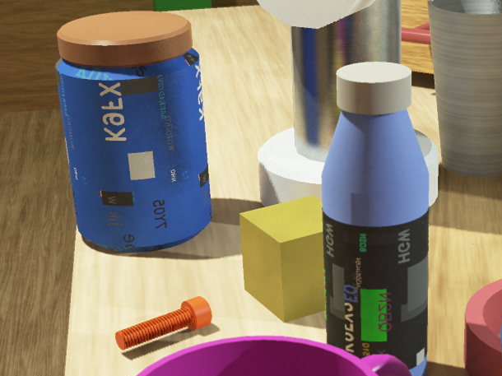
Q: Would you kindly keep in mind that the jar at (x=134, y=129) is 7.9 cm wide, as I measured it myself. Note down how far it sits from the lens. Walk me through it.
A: True size ≈ 7.9 cm (from the question)
Edges: (65, 138), (204, 125)
Size in the image = √((204 − 65)² + (138 − 125)²) = 140 px
Focal length ≈ 1090 px
Distance = focal length × true size / size in the image = 1090 × 7.9 / 140 = 61.5 cm
